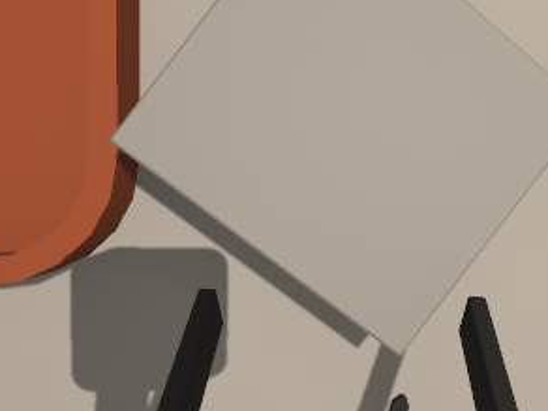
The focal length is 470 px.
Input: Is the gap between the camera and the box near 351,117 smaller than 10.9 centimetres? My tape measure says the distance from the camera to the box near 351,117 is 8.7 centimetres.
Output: Yep
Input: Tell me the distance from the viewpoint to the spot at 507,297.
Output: The depth is 11 centimetres.
